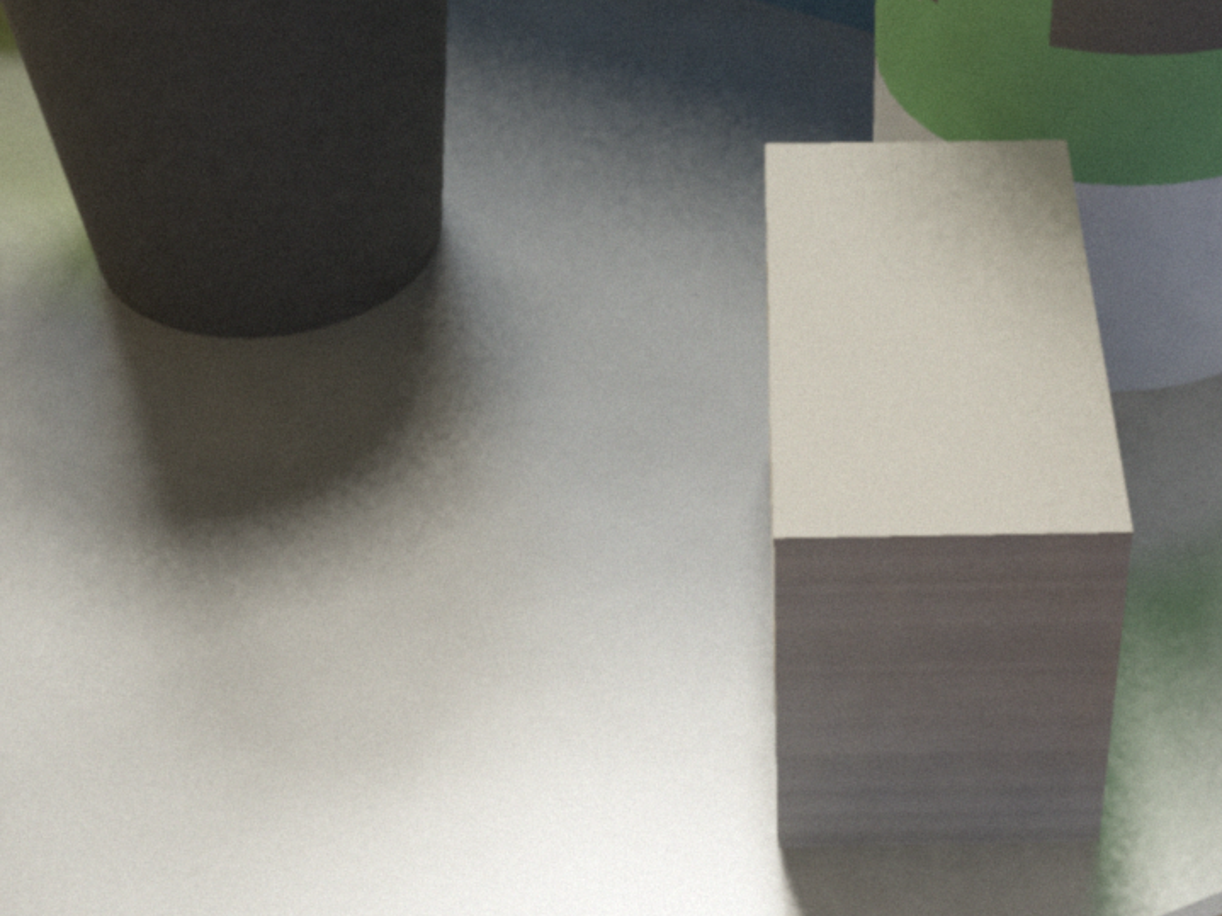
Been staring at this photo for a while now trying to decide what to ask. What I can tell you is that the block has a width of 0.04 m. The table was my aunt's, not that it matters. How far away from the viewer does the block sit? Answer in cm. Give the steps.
Real size ≈ 4.0 cm (as stated)
Edges: (770, 495), (1123, 489)
Size in pixels = √((1123 - 770)² + (495 - 489)²) = 353 px
Focal length ≈ 2670 px
Distance from the camera = focal length × real size / size in pixels = 2670 × 4.0 / 353 = 30.3 cm
